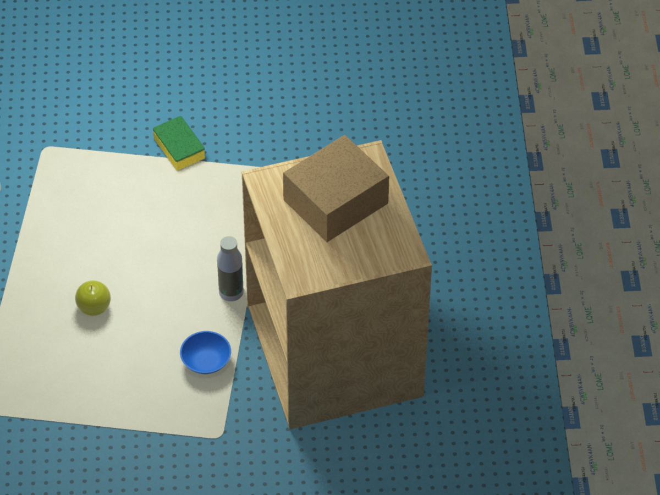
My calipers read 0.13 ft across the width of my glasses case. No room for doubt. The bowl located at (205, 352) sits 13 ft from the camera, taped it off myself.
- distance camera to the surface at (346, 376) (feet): 12
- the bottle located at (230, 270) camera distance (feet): 13
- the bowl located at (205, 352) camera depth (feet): 13
